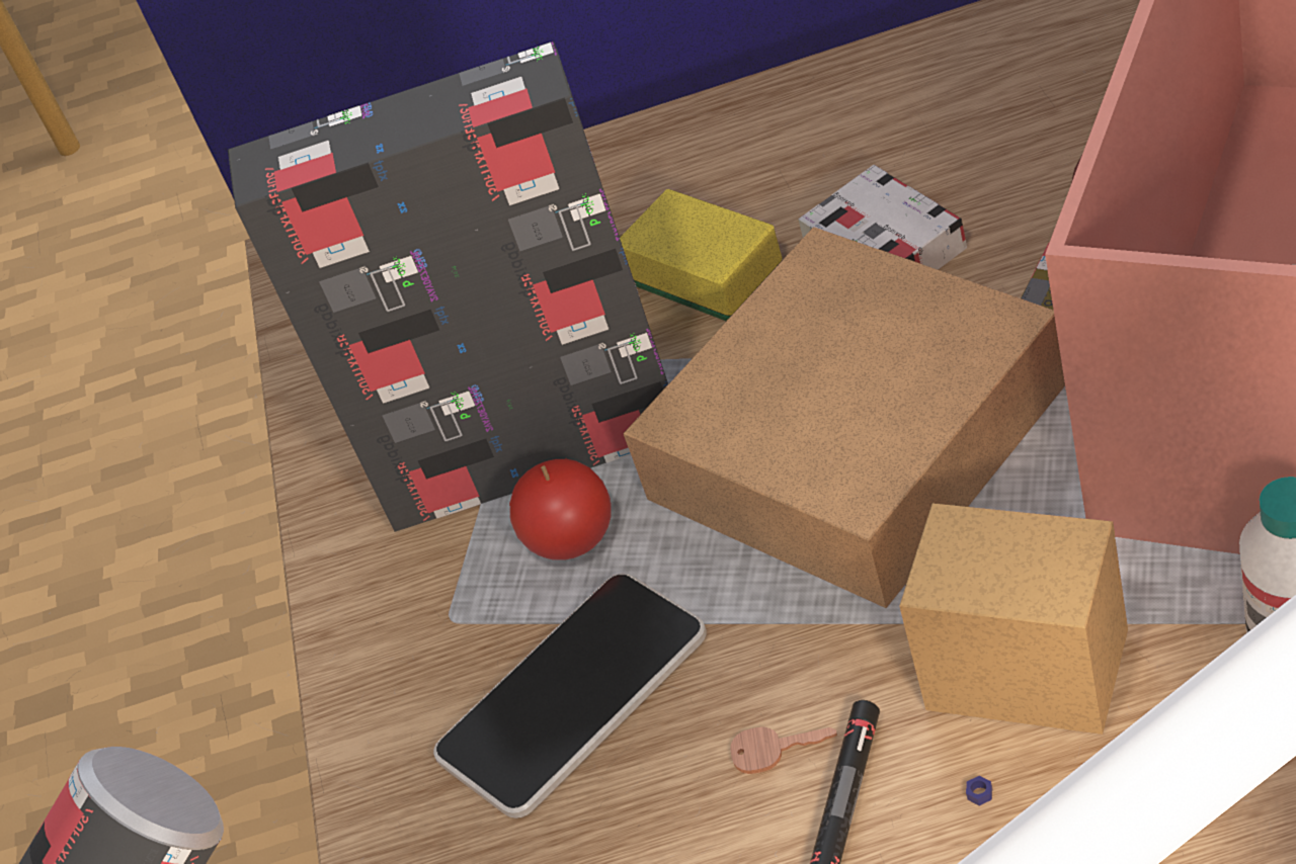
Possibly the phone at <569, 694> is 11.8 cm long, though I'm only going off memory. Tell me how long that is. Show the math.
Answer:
Distance from the camera ~ 129.9 cm
Edge pixels: (472, 788), (666, 597)
Size in pixels = sqrt((666 - 472)**2 + (788 - 597)**2) = 272 px
Focal length ~ 2280 px
Physical size = distance from the camera * size in pixels / focal length = 129.9 * 272 / 2280 = 15.5 cm
